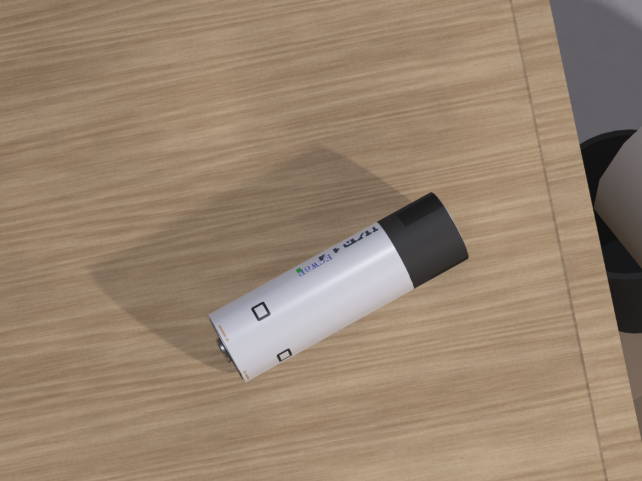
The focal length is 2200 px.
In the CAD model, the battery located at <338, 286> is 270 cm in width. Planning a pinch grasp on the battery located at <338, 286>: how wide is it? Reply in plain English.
I think there's been a mix-up: it looks like 2 cm, not 270 cm.
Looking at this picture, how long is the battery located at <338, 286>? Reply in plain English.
Maybe 7.2 cm.
